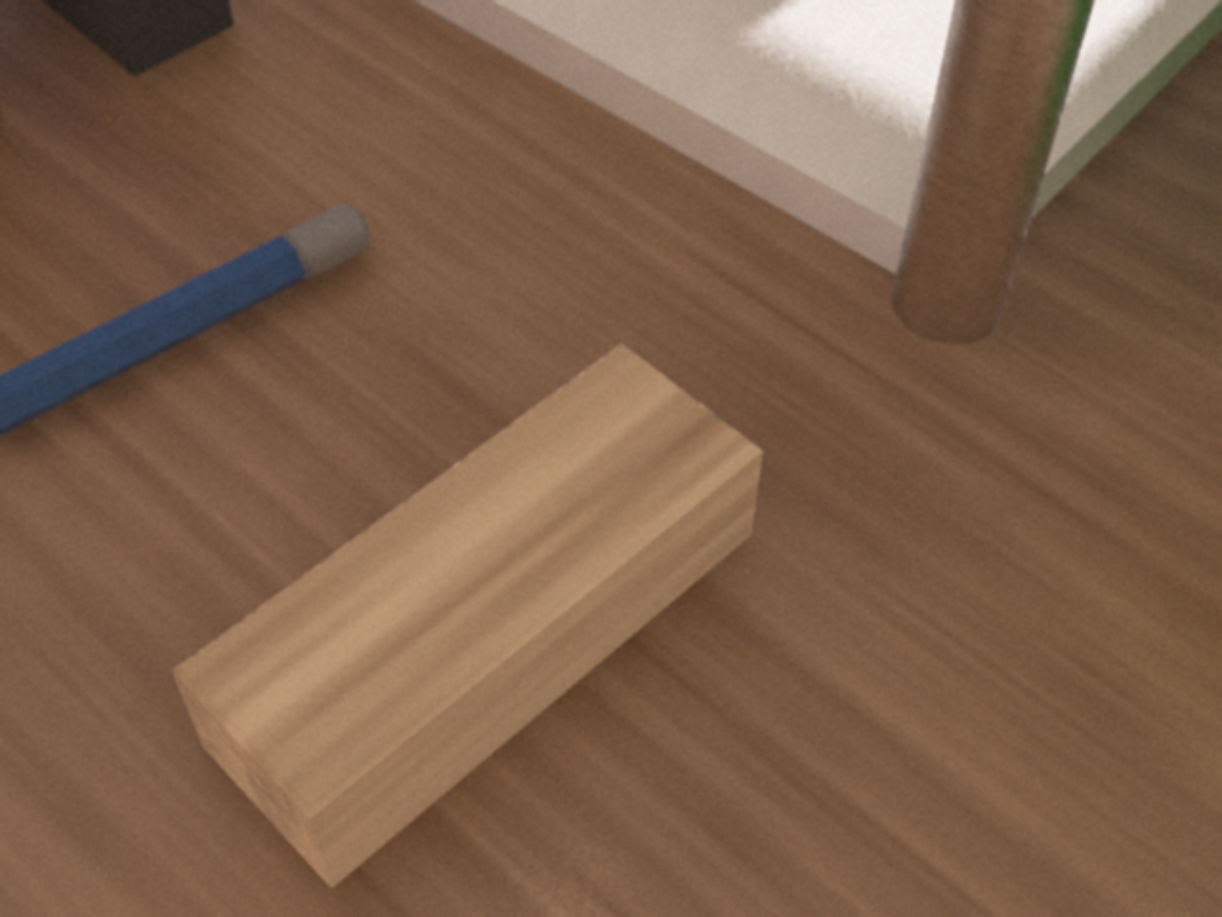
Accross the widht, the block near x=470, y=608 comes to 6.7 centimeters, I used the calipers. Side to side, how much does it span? It's 6.7 centimeters, as stated.
